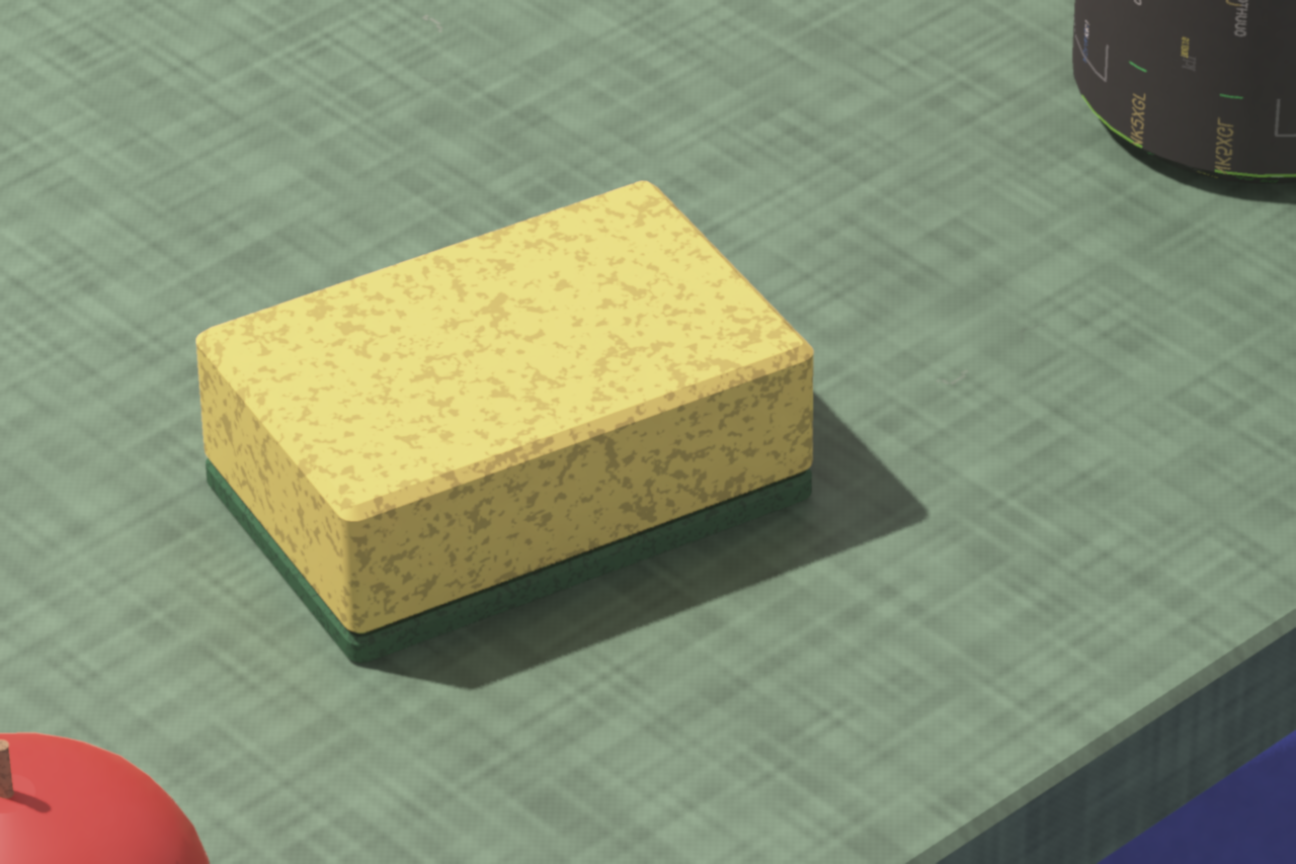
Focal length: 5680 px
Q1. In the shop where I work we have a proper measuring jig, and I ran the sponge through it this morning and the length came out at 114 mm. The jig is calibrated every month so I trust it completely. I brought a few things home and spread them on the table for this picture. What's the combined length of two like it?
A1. 228 mm

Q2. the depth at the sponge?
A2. 1082 mm

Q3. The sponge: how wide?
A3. 75 mm

